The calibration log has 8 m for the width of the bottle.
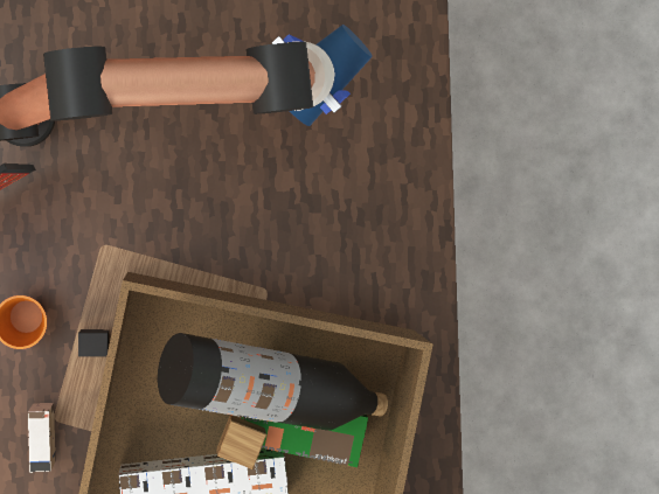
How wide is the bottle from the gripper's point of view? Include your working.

8 m can't be right, so I'll go by the picture.
Depth ≈ 192.5 cm
Endpoints: (266, 420), (279, 352)
Apparent size = √((279 - 266)² + (420 - 352)²) = 69 px
Focal length ≈ 1560 px
True size = depth × apparent size / focal length = 192.5 × 69 / 1560 = 8.5 cm
